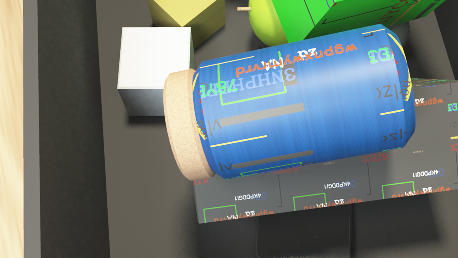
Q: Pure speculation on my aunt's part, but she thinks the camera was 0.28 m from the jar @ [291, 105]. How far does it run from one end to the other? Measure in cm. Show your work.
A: Depth: about 28.3 cm
Edge pixels: (167, 130), (411, 81)
Apparent span = sqrt((411 - 167)^2 + (130 - 81)^2) = 249 px
Focal length: about 600 px
True span = depth * apparent span / focal length = 28.3 * 249 / 600 = 11.7 cm
